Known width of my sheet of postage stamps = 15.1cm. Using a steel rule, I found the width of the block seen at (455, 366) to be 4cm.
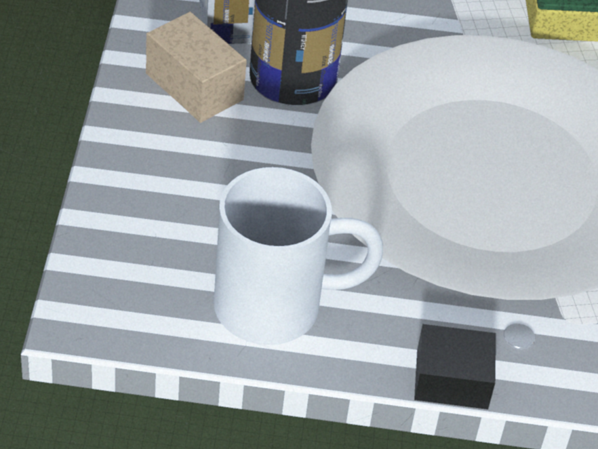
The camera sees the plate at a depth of 98.3cm.
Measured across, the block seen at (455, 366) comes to 4cm.
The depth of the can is 96cm.
